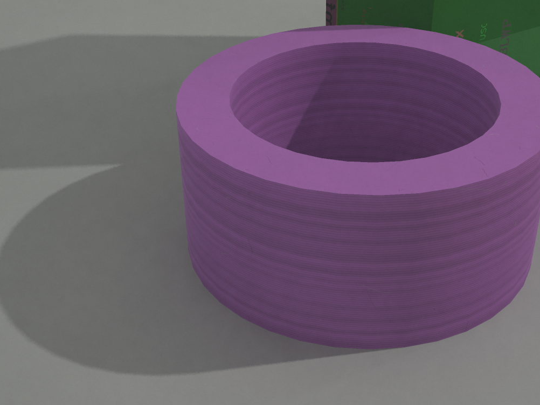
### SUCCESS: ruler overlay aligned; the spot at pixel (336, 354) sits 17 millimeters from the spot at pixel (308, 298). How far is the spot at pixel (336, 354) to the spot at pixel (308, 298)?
17 millimeters

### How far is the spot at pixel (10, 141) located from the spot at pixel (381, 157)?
136 millimeters

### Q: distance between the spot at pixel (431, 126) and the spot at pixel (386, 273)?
82 millimeters

